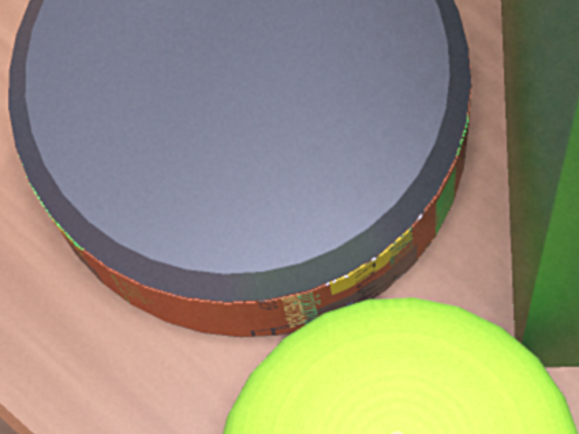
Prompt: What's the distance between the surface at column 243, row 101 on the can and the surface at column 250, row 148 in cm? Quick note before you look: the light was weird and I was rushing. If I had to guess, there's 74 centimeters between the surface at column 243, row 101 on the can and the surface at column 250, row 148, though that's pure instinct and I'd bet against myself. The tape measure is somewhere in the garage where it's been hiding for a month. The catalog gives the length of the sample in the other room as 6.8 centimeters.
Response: Looks like 0.9 centimeters.

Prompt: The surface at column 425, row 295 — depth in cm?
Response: That's 34.2 centimeters.

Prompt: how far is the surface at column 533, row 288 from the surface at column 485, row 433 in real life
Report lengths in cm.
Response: About 2.5 centimeters apart.

